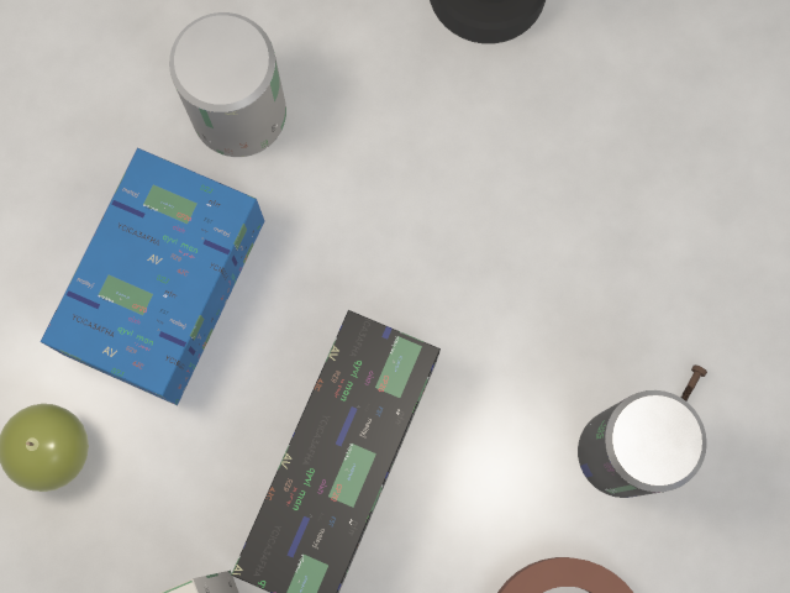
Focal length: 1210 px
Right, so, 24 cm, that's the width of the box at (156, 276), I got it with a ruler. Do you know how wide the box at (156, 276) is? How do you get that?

Physical size = 24.0 cm (from the question)
So the width is 24.0 cm.
